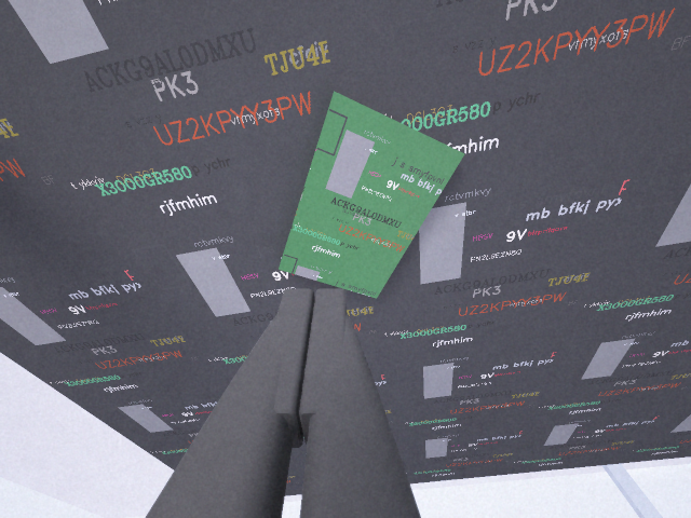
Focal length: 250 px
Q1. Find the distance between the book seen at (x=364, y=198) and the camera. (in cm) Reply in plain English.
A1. Roughly 24.8 centimetres.

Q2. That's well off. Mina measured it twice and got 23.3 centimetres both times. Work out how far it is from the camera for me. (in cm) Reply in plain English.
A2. The depth is 23.3 centimetres.

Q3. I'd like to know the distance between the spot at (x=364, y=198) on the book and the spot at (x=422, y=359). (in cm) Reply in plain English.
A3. I get 28.7 centimetres.

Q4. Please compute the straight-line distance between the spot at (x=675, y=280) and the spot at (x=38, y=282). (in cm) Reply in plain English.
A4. Straight line: 78.2 centimetres.

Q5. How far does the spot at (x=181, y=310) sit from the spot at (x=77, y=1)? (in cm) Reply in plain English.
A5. 28.8 centimetres

